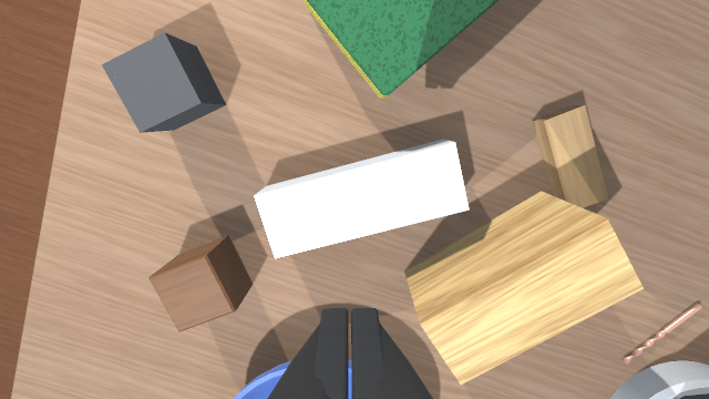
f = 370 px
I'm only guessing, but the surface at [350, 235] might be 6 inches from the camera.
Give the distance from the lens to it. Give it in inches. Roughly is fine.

Looks like 8 inches.

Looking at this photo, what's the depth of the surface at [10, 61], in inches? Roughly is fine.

Its depth is about 35 inches.

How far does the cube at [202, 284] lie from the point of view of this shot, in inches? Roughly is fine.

Approximately 7 inches.

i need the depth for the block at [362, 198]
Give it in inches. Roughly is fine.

7 inches, roughly.

